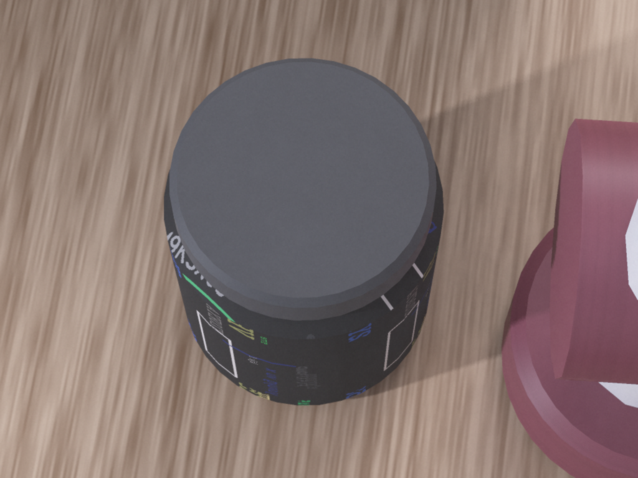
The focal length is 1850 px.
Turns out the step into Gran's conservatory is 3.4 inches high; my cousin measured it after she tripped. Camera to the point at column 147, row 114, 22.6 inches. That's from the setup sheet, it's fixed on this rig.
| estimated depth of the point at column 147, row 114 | 22.6 inches |
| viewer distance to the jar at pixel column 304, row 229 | 18.1 inches |
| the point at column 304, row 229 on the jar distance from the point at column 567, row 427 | 4 inches |
